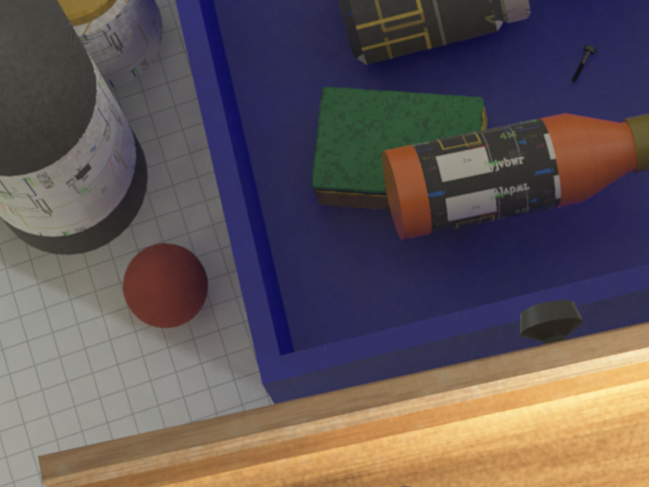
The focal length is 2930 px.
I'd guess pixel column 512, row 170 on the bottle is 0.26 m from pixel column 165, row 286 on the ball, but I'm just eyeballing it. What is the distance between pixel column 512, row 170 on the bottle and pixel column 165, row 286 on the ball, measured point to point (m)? About 0.2 m
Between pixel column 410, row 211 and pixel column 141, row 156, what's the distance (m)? About 0.18 m
